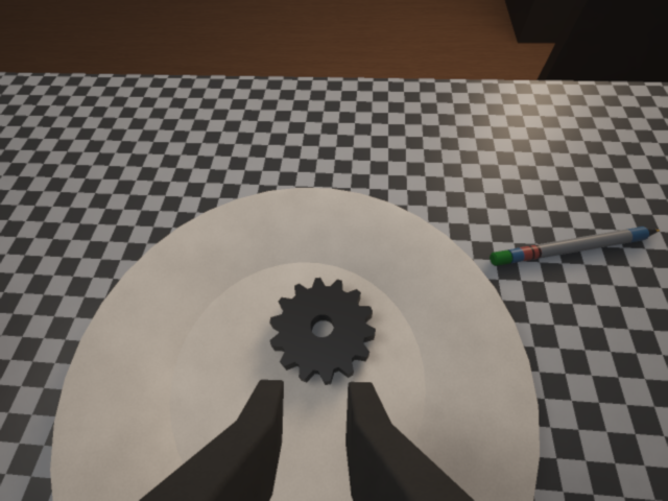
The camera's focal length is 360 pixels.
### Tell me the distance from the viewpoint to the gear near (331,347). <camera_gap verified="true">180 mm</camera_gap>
180 mm

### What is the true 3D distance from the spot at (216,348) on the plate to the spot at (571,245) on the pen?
210 mm

